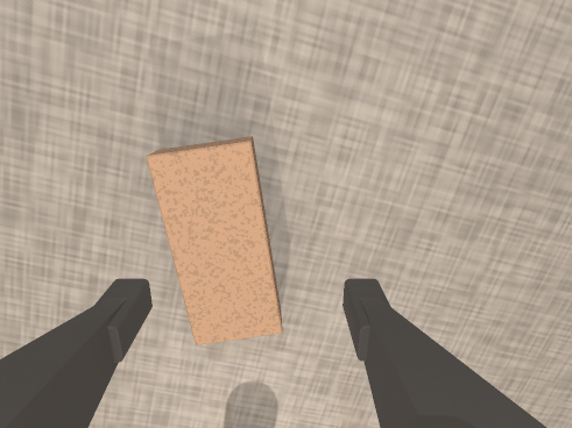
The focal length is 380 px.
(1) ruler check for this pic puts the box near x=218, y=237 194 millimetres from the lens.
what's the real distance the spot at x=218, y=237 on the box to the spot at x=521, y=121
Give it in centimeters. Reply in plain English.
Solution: The 3D distance between the spot at x=218, y=237 on the box and the spot at x=521, y=121 comes to 17.4 centimeters.
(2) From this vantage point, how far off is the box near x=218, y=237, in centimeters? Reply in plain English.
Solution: The camera sees the box near x=218, y=237 at a depth of 19.4 centimeters.
